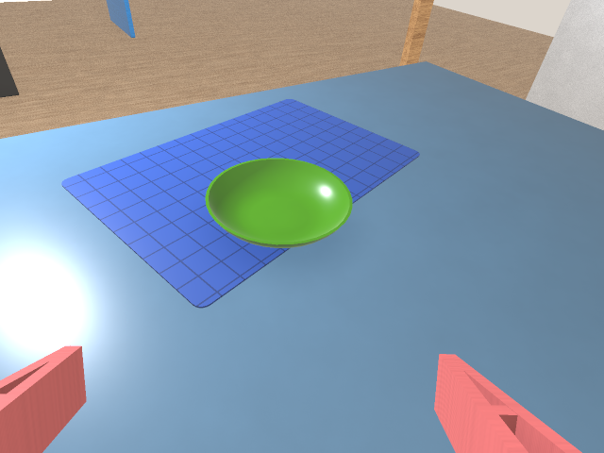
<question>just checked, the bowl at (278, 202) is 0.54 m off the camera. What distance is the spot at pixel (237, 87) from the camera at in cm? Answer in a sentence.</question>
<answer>Measured from the camera, the spot at pixel (237, 87) is 298.4cm away.</answer>
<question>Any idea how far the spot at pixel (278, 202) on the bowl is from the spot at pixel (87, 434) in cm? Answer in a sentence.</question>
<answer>The segment joining the spot at pixel (278, 202) on the bowl and the spot at pixel (87, 434) has a length of 33.8cm.</answer>
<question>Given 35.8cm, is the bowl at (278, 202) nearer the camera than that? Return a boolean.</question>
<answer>False</answer>
